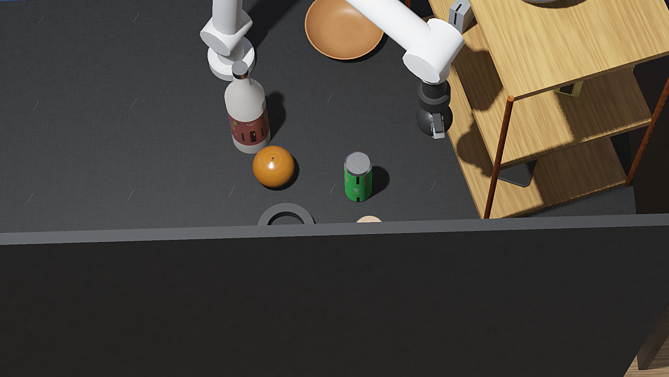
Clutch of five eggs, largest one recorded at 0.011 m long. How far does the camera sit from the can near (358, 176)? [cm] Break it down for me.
Real size: about 5.2 cm
Edge pixels: (344, 176), (371, 176)
Size in the image = 371 - 344 = 27 px
Focal length: about 1500 px
Depth = focal length * real size / size in the image = 1500 * 5.2 / 27 = 288.9 cm
